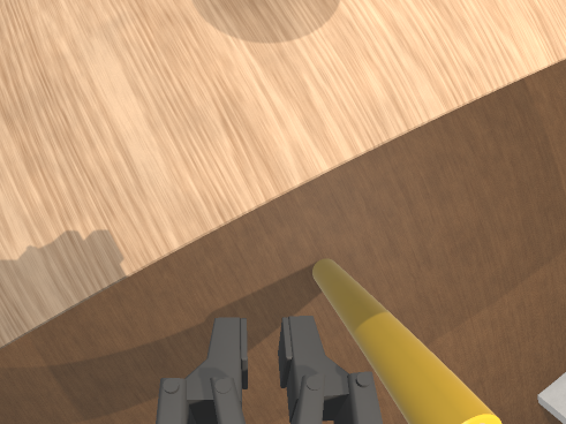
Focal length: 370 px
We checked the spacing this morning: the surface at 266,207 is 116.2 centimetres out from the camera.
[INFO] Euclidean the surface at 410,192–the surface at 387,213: 11.1 centimetres.
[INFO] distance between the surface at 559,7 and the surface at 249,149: 41.4 centimetres.
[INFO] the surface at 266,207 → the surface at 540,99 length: 122.3 centimetres.
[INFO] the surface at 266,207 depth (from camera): 116.2 centimetres.
